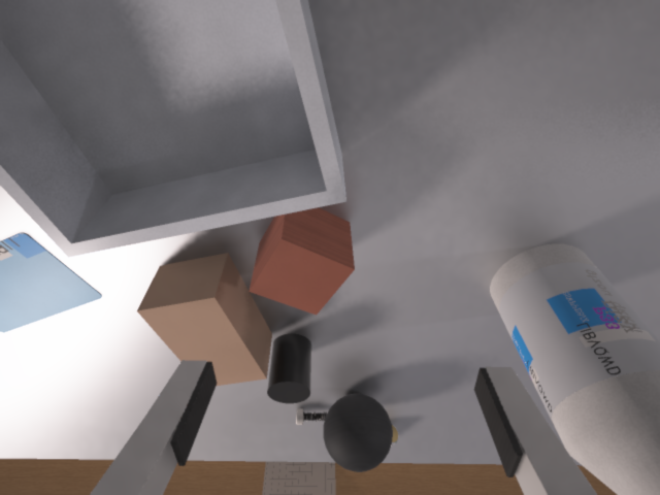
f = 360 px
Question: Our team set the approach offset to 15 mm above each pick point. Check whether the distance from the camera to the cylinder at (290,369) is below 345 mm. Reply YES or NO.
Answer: YES.

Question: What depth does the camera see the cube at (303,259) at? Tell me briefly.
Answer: Around 151 mm.

